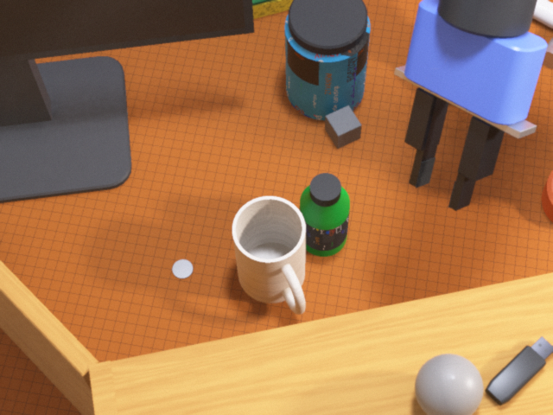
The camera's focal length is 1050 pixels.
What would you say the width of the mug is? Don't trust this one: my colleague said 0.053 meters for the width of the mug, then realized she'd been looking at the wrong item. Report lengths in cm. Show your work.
Depth ≈ 99.8 cm
Edges: (236, 255), (304, 255)
Size in the image = 304 − 236 = 68 px
Physical size = depth × size in the image ÷ focal length = 99.8 × 68 ÷ 1050 = 6.5 cm
